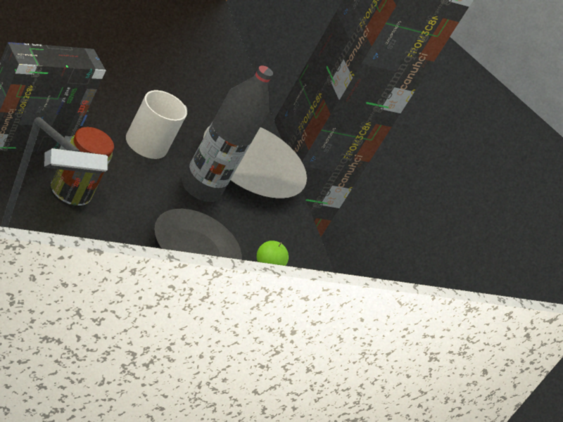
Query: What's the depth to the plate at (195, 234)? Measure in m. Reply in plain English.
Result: The depth is 2.54 m.
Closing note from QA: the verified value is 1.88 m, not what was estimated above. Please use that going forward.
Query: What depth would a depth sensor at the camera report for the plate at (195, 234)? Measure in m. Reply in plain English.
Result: The answer is 1.88 m.
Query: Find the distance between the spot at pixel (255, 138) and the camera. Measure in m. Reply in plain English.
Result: 2.13 m from the camera.
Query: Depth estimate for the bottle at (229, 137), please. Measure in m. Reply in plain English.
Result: 1.88 m from the camera.
